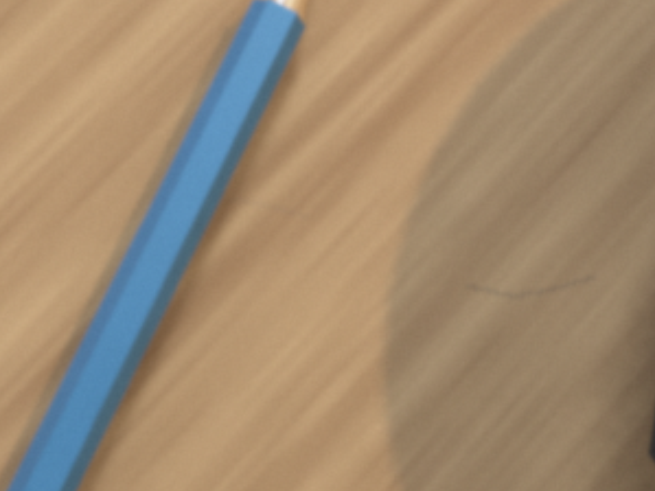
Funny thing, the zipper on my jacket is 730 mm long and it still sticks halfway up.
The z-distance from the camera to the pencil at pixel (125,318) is 113 mm.
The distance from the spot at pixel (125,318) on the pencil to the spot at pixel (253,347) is 21 mm.
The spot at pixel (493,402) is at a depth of 132 mm.
